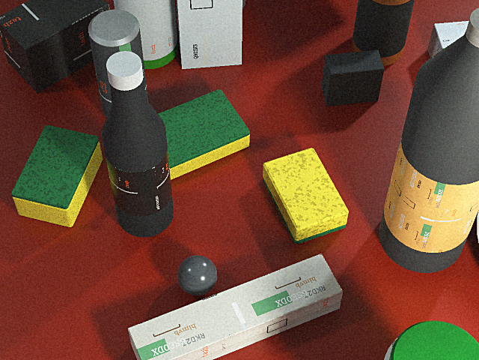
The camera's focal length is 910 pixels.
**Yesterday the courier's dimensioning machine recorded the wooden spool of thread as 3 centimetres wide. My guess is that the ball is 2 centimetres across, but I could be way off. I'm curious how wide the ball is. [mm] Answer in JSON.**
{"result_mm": 38}

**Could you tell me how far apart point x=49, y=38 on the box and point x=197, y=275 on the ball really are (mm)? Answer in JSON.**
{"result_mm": 331}

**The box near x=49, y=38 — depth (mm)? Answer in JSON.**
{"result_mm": 1008}

